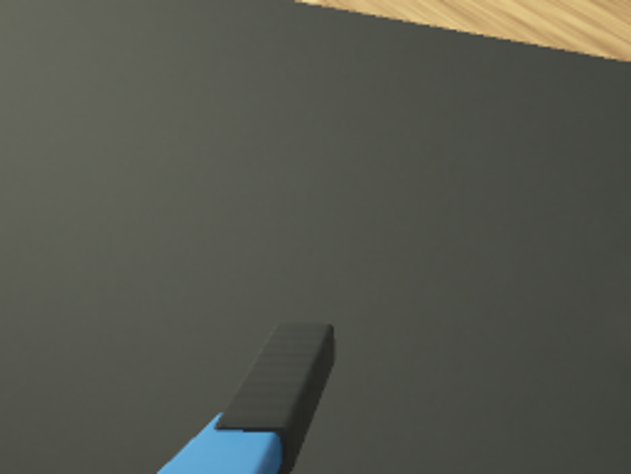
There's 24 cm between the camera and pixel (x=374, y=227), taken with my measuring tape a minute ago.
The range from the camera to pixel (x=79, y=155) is 29.5 cm.
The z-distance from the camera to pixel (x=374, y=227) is 24 cm.
